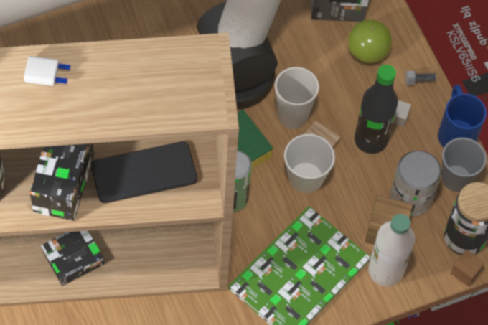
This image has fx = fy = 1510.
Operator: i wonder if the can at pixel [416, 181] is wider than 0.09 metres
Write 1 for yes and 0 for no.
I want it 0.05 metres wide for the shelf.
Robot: 0
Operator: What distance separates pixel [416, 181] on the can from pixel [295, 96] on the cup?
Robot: ~0.29 metres.
